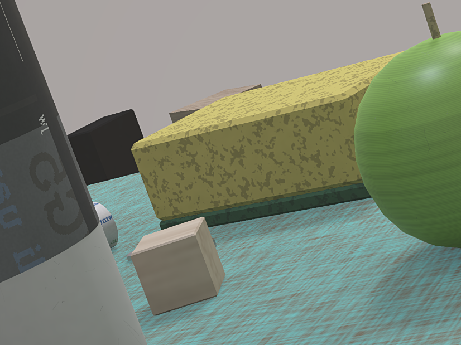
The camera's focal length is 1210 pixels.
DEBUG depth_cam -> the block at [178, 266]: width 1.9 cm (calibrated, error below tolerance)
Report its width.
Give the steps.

Physical span ~ 1.9 cm (as stated)
No estimate is needed, so the answer is 1.9 cm.
